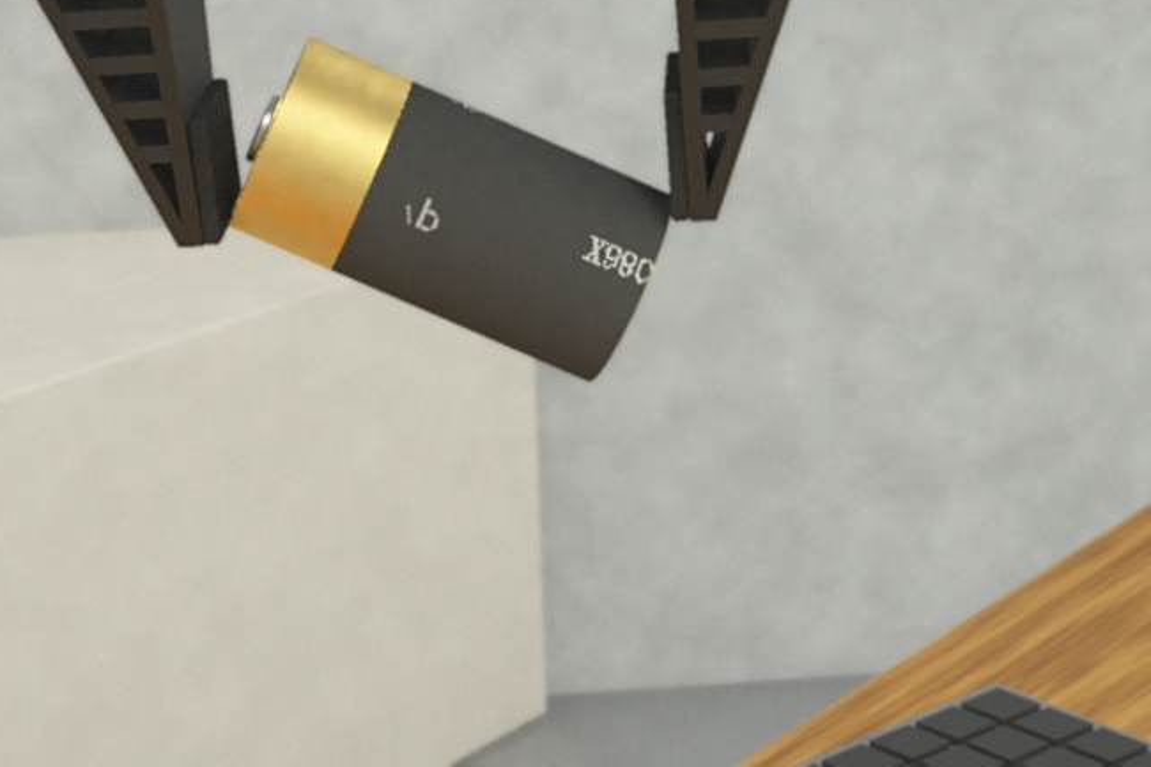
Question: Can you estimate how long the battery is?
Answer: ~51 millimeters

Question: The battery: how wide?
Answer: ~25 millimeters

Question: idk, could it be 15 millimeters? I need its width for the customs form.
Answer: ~25 millimeters

